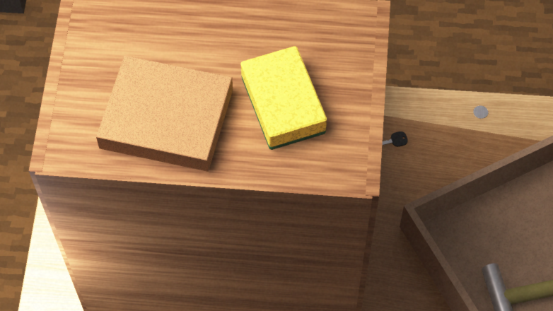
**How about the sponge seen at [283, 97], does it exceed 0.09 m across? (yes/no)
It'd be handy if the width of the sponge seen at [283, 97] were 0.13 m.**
No

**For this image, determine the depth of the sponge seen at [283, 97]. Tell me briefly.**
1.42 m from the camera.

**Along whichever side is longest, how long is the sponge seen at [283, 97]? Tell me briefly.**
around 0.11 m

